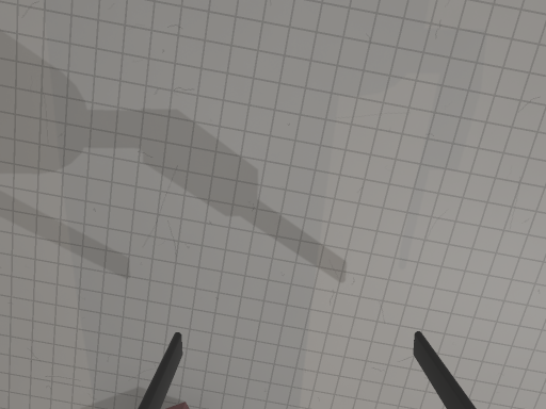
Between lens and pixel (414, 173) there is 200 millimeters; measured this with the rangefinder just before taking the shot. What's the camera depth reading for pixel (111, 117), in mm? approximately 198 millimeters
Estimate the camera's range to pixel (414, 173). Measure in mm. 200 millimeters
